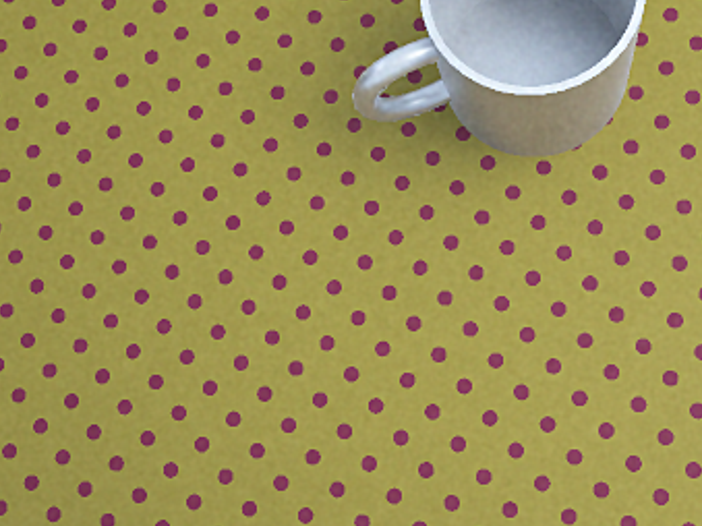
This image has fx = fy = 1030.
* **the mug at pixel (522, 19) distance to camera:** 44.9 centimetres
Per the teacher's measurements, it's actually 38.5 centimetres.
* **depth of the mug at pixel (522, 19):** 38.5 centimetres
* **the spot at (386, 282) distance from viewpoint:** 38.2 centimetres
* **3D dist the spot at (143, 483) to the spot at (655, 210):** 21.2 centimetres
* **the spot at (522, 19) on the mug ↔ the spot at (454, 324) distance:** 11.7 centimetres
